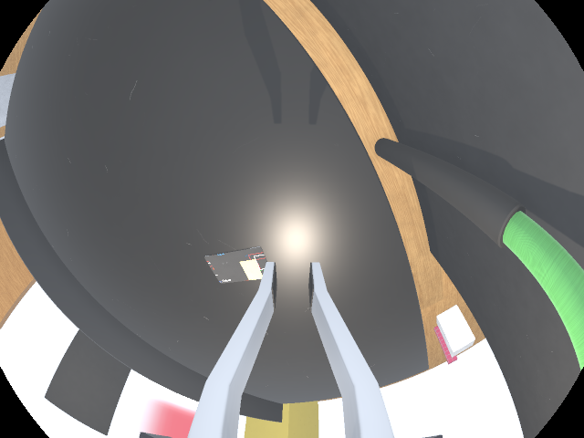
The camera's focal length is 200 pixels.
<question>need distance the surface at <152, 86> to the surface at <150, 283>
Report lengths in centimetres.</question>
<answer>Roughly 32.5 centimeters.</answer>
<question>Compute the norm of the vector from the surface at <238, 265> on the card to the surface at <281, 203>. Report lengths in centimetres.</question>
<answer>Roughly 11 centimeters.</answer>
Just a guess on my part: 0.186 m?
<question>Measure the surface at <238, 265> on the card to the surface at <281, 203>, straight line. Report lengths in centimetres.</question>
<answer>Roughly 11 centimeters.</answer>
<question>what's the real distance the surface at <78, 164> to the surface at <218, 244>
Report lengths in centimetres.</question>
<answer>Roughly 28.4 centimeters.</answer>
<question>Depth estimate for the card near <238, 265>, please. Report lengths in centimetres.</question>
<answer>Roughly 26.4 centimeters.</answer>
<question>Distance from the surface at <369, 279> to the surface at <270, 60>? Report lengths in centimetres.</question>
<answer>Roughly 29.8 centimeters.</answer>
